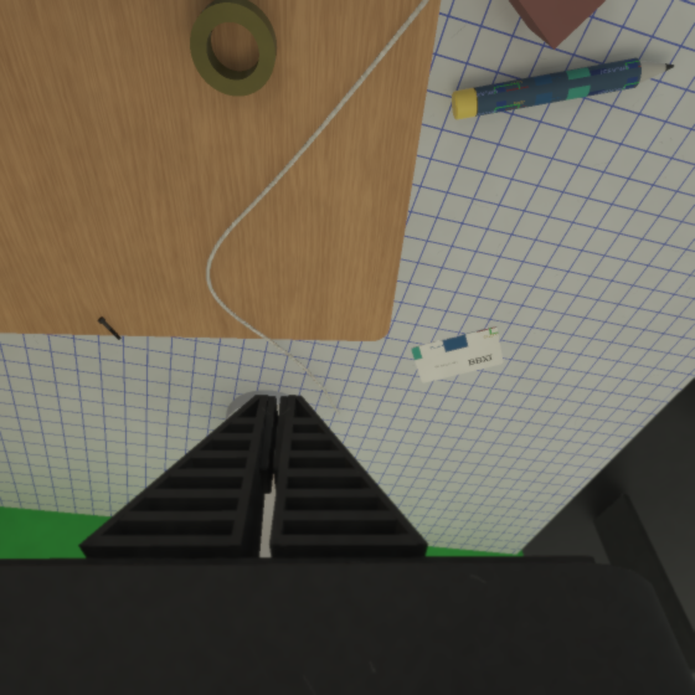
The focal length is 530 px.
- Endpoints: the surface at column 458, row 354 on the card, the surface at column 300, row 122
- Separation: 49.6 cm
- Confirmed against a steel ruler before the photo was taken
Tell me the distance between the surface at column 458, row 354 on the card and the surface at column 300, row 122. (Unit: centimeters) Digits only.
49.6

